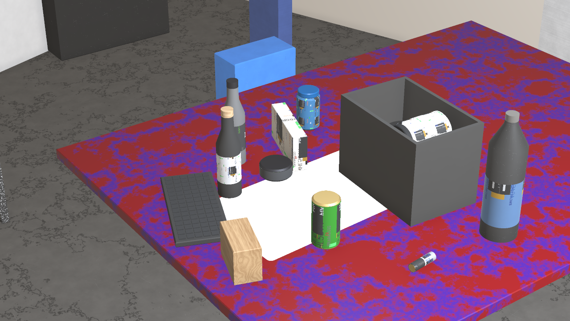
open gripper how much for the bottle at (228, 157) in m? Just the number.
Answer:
0.06
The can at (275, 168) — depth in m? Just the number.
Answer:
2.58
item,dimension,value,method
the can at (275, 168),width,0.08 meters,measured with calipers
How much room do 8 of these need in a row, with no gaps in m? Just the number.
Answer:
0.64
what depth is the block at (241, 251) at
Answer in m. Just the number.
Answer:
2.09
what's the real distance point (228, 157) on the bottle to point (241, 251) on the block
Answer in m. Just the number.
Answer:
0.34
